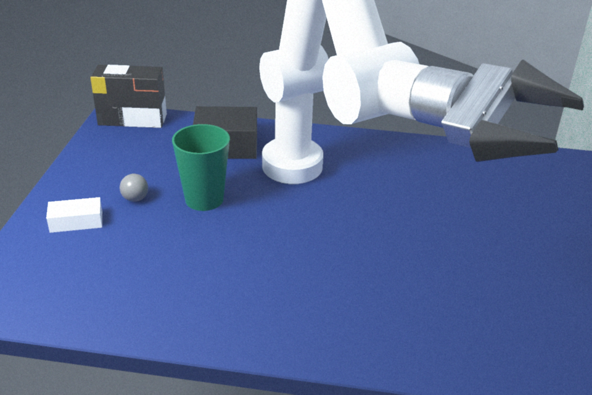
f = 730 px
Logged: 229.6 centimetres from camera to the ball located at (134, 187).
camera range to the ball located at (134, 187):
229.6 centimetres
